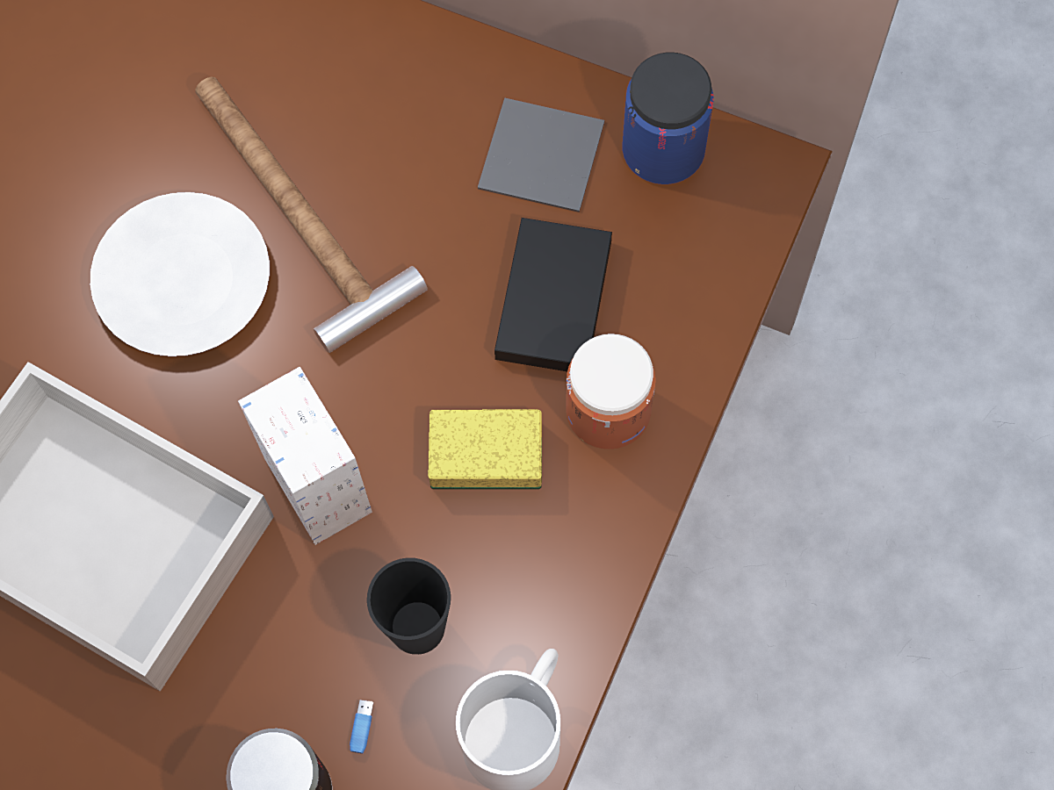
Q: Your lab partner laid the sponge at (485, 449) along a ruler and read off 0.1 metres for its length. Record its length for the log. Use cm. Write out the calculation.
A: Physical size = 10.0 cm, as given
No estimate is needed, so the answer is 10.0 cm.
